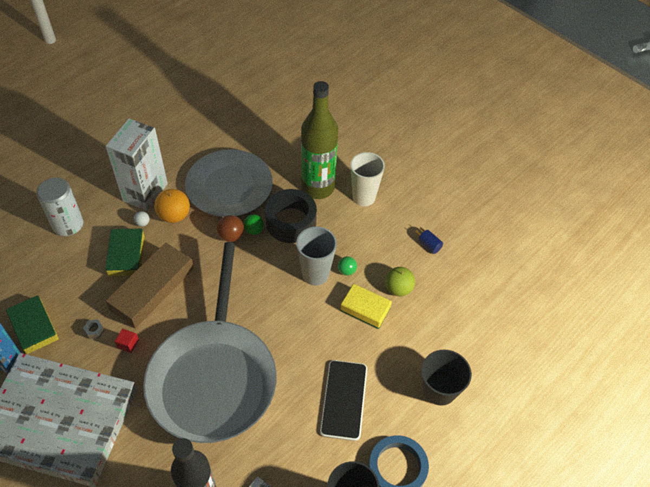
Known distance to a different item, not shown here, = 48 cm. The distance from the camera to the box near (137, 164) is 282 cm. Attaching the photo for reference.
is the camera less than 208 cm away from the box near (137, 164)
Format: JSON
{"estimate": false}
